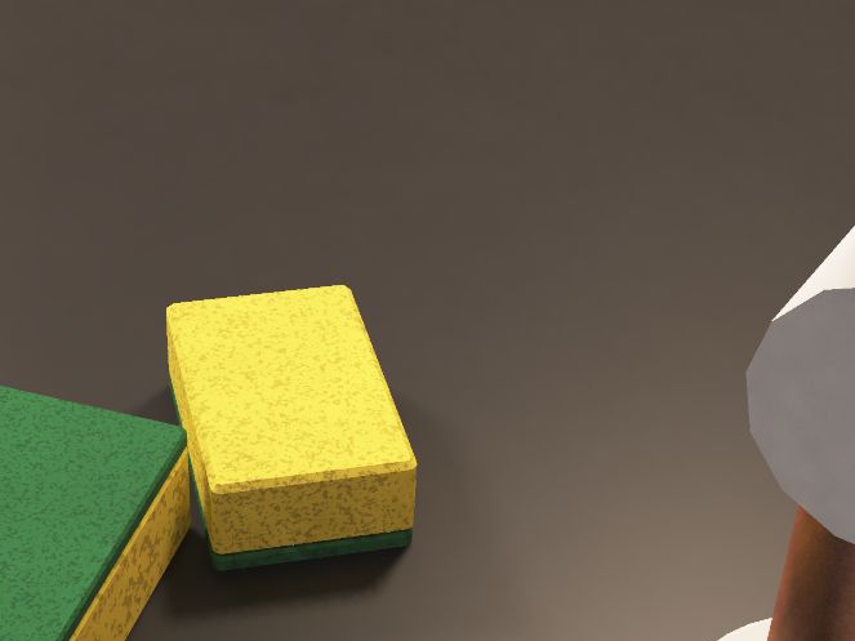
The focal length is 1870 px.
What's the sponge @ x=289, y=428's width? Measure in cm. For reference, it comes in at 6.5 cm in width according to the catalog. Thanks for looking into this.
6.5 centimeters wide.
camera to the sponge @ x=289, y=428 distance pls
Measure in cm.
57.1 centimeters.
